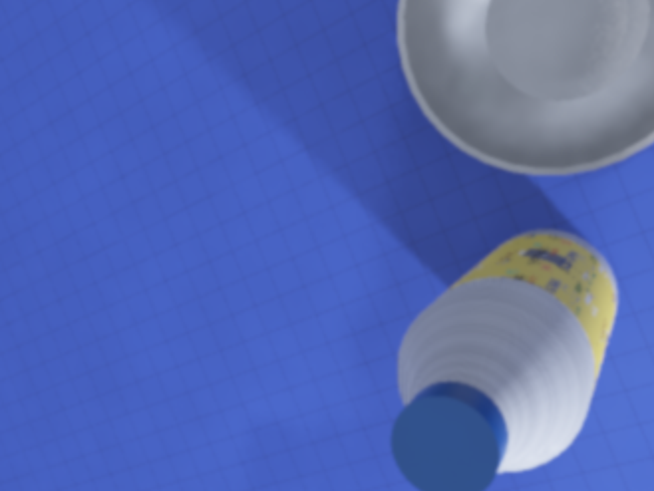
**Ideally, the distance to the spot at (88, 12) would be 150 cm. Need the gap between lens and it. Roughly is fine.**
47 cm

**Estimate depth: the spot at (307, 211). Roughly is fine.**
44 cm

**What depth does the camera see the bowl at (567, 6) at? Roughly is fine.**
37 cm

